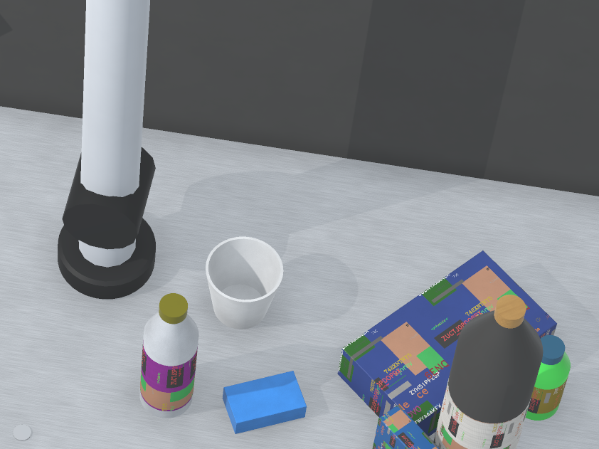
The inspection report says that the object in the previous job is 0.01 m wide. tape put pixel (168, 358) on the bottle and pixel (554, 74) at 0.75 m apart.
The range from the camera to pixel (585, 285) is 4.58 m.
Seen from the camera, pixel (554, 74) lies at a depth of 4.43 m.
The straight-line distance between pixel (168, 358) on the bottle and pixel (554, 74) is 0.75 m.
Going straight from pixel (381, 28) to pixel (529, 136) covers 0.34 m.
